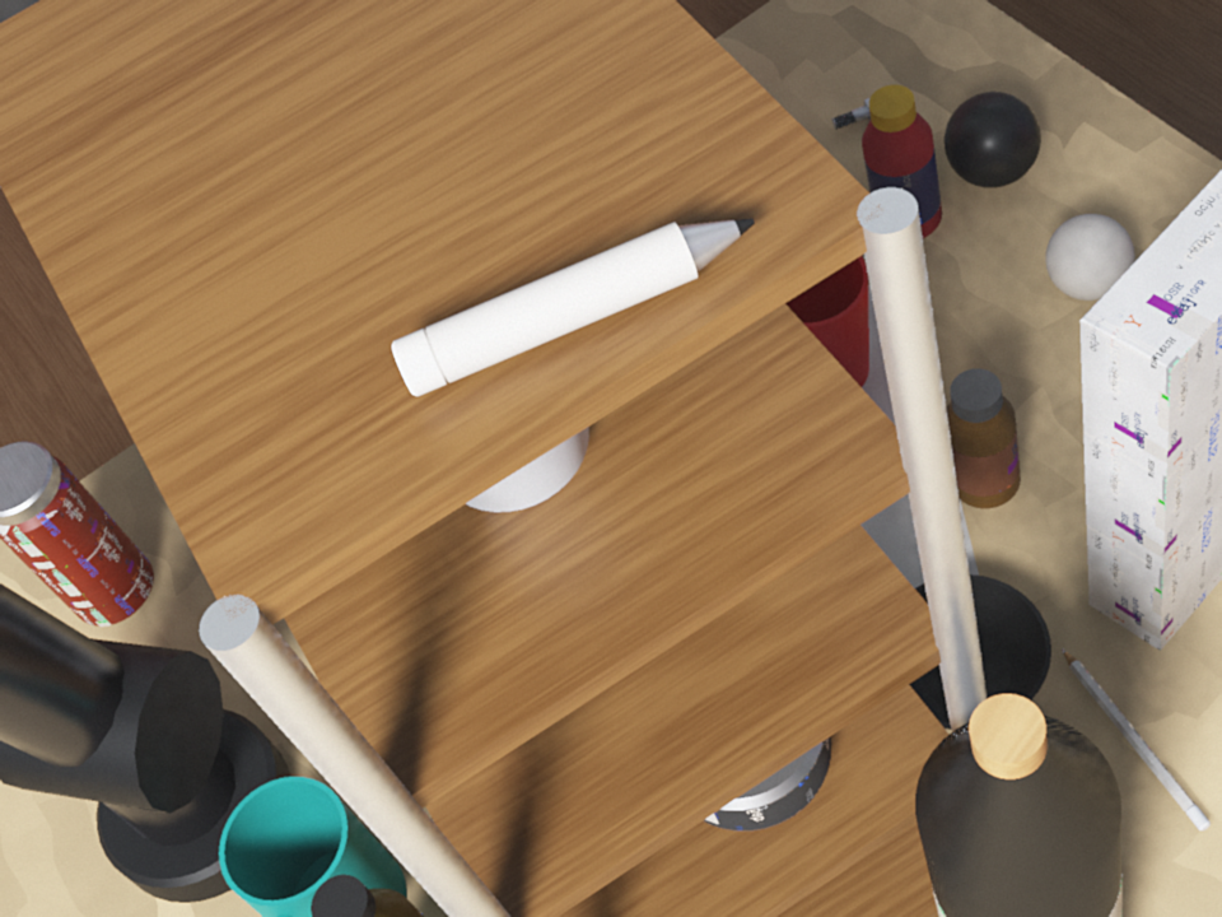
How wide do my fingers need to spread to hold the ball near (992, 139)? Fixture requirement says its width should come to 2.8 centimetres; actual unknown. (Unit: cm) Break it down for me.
Depth ≈ 123.8 cm
Endpoints: (958, 174), (1026, 105)
Apparent size = √((1026 - 958)² + (174 - 105)²) = 97 px
Focal length ≈ 1810 px
Physical size = depth · apparent size / focal length = 123.8 · 97 / 1810 = 6.6 cm
